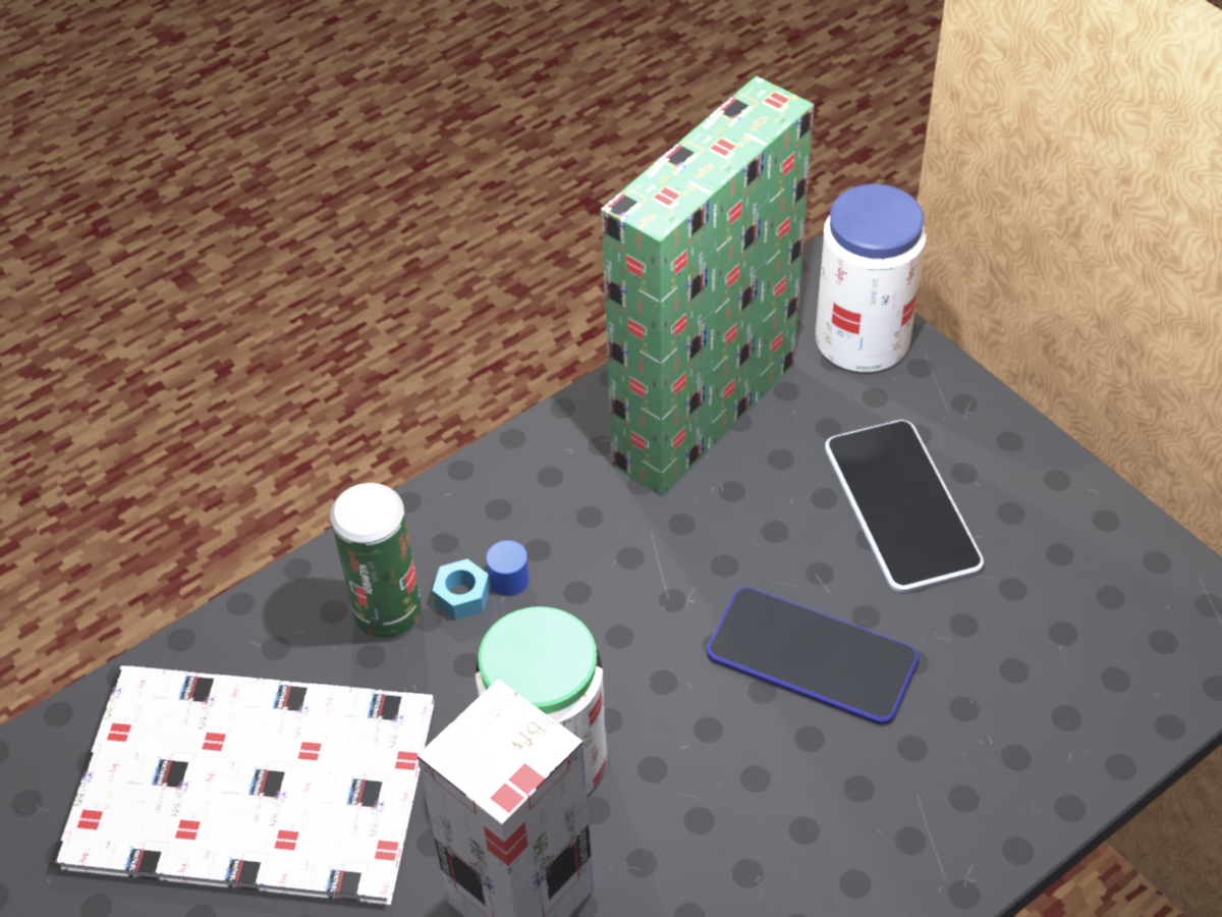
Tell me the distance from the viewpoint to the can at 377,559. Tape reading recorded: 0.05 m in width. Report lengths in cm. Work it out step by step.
Physical span = 5.0 cm, as given
Edge pixels: (342, 569), (411, 553)
Apparent span = √((411 − 342)² + (569 − 553)²) = 71 px
Focal length ≈ 1850 px
Depth = focal length × physical span / apparent span = 1850 × 5.0 / 71 = 130.3 cm
